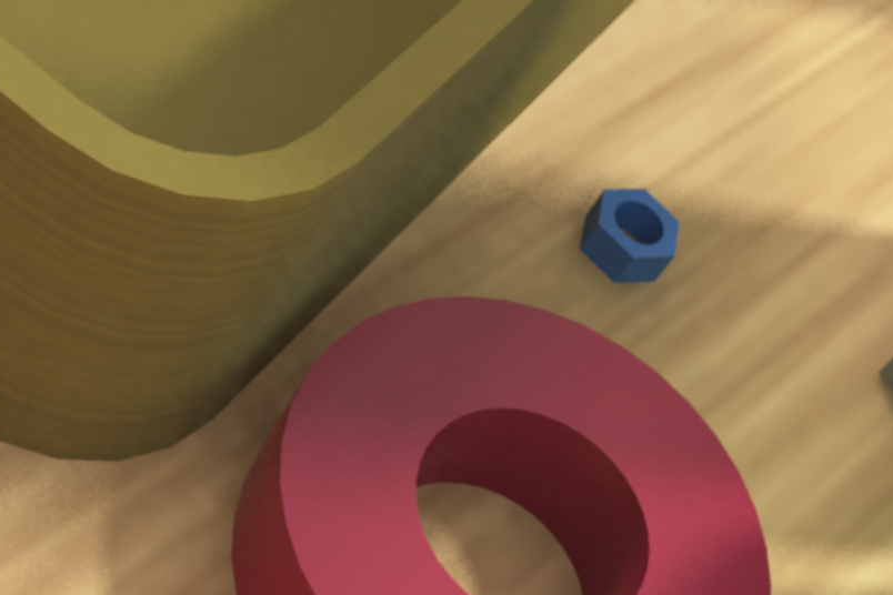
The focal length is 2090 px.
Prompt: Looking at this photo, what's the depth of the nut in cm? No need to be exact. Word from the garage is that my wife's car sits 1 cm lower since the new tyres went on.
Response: 32

